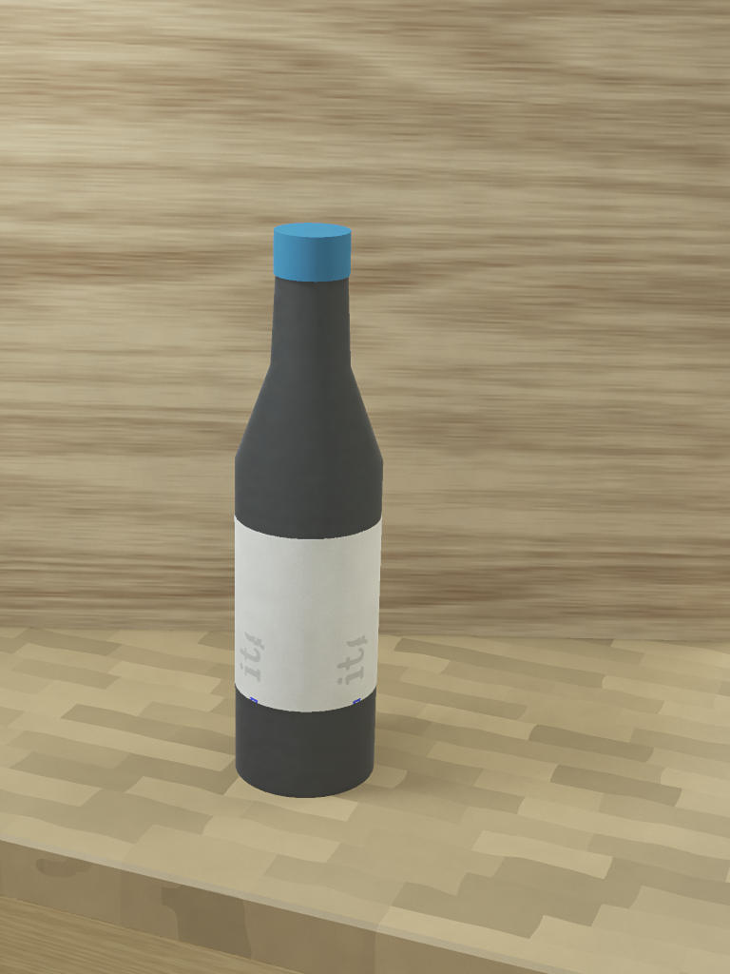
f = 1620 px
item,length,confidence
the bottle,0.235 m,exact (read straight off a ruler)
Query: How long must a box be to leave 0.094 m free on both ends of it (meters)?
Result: 0.423 m
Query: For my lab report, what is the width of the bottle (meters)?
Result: 0.059 m
